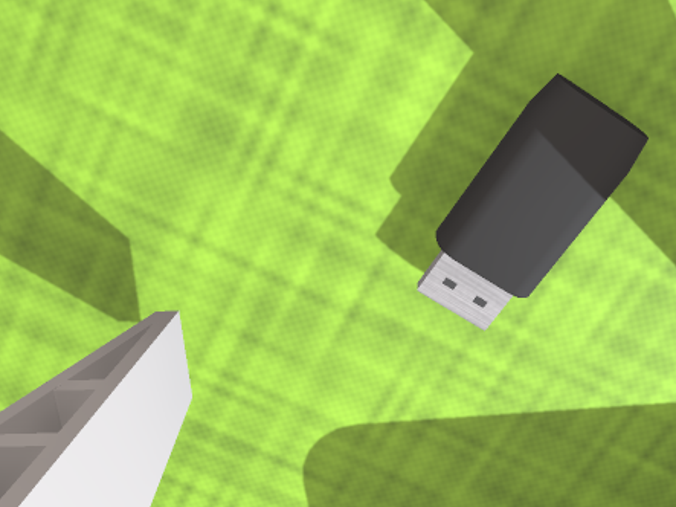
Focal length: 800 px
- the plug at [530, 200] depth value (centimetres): 12.3
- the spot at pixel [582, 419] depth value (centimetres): 14.9
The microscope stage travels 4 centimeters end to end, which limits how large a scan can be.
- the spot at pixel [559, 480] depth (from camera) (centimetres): 15.5
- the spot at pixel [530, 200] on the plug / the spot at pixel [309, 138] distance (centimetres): 3.8
